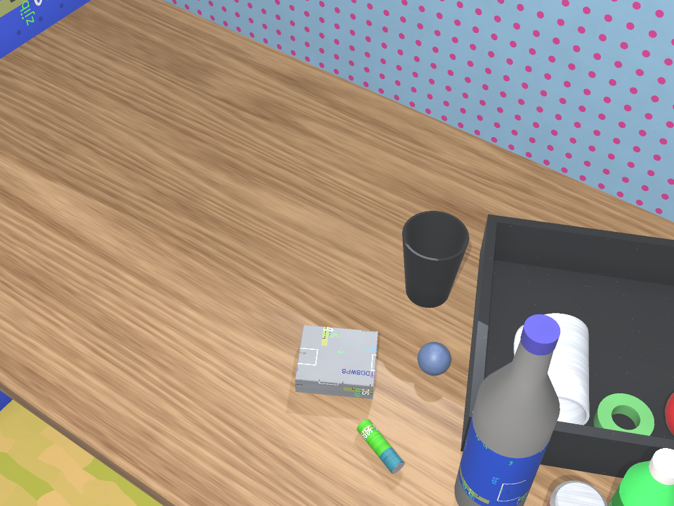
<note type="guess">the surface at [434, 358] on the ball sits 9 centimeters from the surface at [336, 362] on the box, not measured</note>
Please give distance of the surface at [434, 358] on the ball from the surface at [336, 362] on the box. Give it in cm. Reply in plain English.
About 11.4 centimeters.
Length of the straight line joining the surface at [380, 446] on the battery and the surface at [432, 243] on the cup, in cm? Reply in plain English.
About 27.8 centimeters, straight-line.
